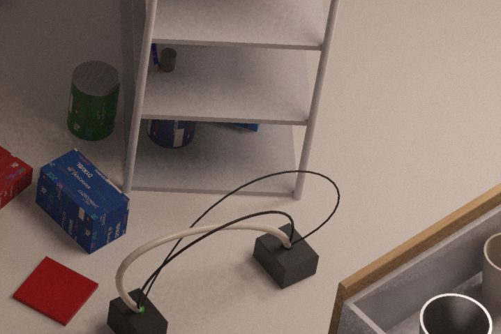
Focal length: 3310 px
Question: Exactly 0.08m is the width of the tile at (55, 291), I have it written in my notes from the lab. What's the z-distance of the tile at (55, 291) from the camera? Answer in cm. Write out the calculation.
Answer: Actual size ~ 8.0 cm (your figure)
Endpoints: (29, 276), (82, 305)
Size in pixels = sqrt((82 - 29)**2 + (305 - 276)**2) = 60 px
Depth = focal length * actual size / size in pixels = 3310 * 8.0 / 60 = 441.3 cm
